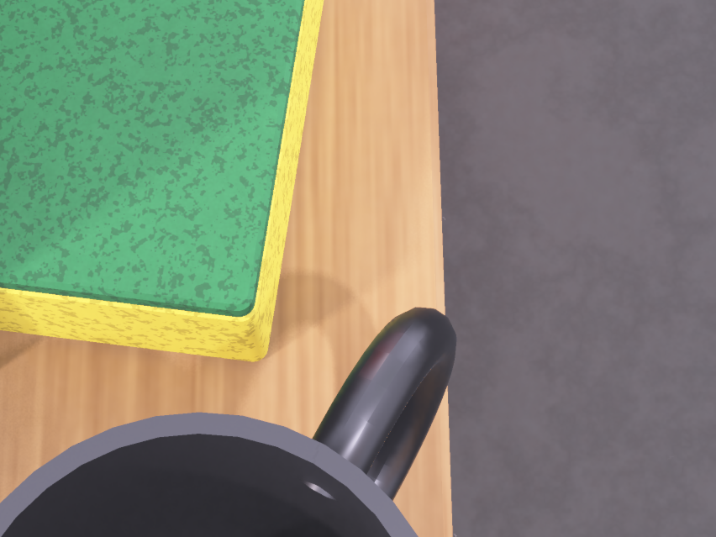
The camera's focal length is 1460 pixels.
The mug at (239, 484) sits 23.4cm from the camera.
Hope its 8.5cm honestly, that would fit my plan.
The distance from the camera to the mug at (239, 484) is 23.4cm.
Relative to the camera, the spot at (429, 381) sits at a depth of 25.6cm.
